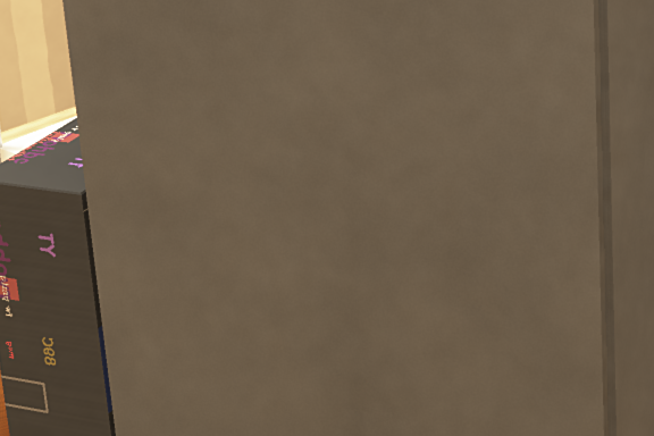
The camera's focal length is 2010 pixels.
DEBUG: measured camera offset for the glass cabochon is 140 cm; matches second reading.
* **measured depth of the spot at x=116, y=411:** 93.7 cm.
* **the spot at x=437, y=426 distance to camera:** 85.9 cm.
